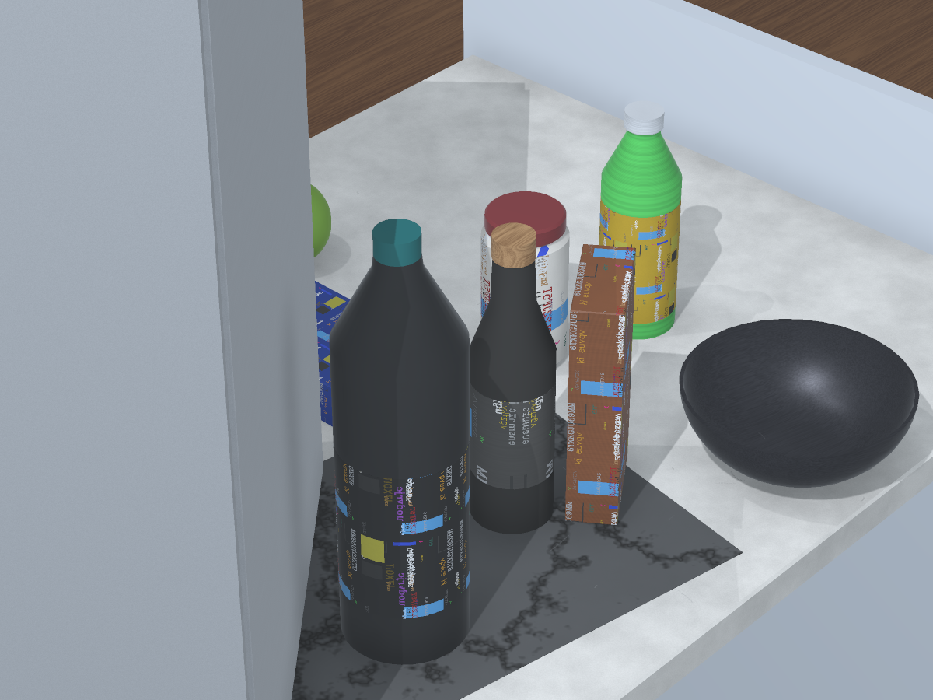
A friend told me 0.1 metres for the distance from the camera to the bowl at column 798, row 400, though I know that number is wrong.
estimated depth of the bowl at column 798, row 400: 1.92 metres
